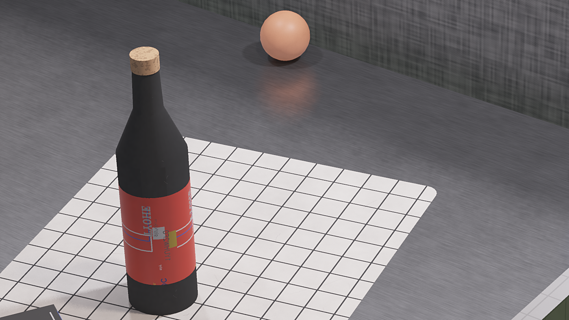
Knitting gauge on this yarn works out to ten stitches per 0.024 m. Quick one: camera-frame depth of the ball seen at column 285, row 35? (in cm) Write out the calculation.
Real size ≈ 6.3 cm
Opposite edges: (260, 35), (309, 35)
Apparent size = 309 - 260 = 49 px
Focal length ≈ 2230 px
Depth = focal length · real size / apparent size = 2230 · 6.3 / 49 = 286.7 cm
